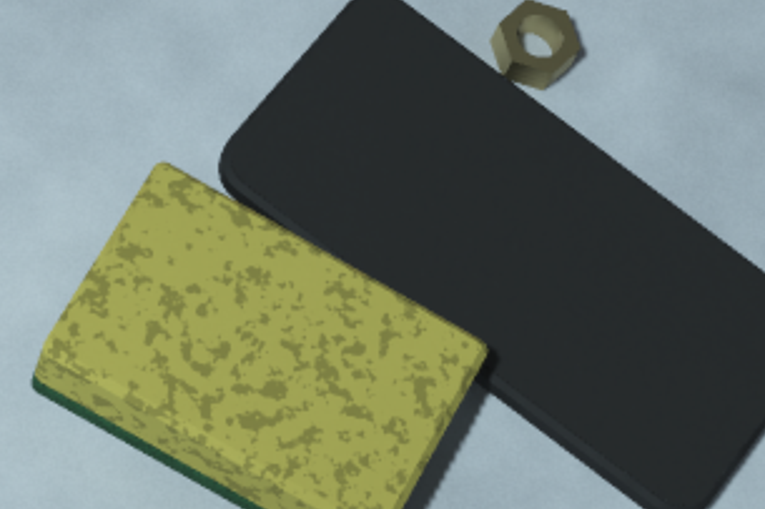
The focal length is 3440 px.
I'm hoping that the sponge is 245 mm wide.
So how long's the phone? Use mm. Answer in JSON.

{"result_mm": 149}

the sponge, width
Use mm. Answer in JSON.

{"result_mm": 63}

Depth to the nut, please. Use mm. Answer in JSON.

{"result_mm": 891}

